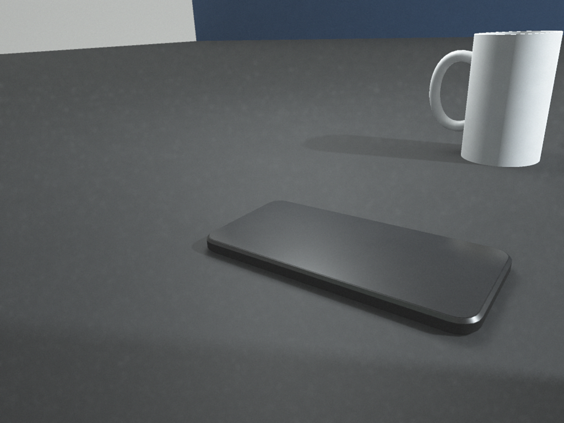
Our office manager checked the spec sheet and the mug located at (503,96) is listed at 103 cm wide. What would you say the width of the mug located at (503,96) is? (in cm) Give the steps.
103 cm can't be right, so I'll go by the picture.
Depth: about 40.3 cm
Opposite edges: (430, 81), (550, 102)
Span in the image = sqrt((550 - 430)^2 + (102 - 81)^2) = 122 px
Focal length: about 450 px
True span = depth * span in the image / focal length = 40.3 * 122 / 450 = 10.9 cm
